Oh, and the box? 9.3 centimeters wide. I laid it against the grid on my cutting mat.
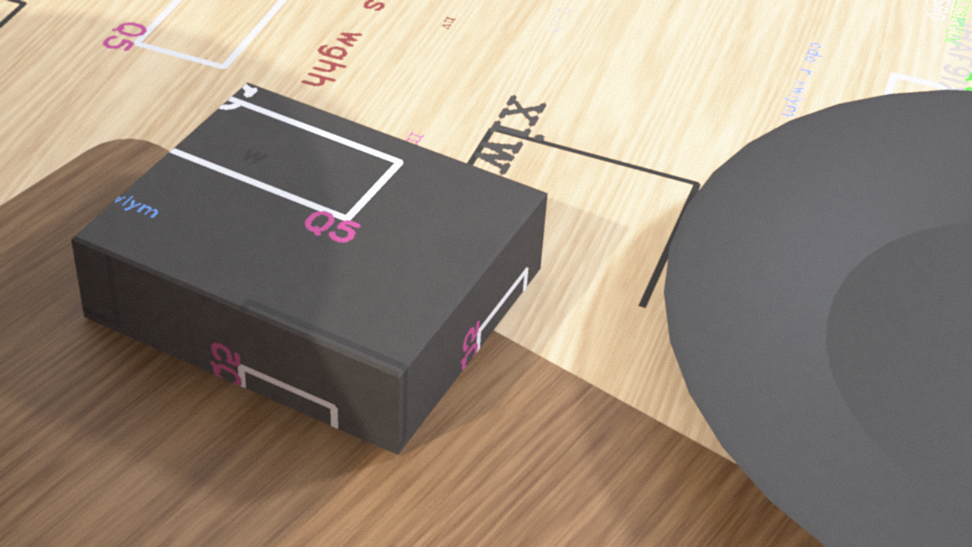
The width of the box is 9.3 centimeters.
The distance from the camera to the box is 37.5 centimeters.
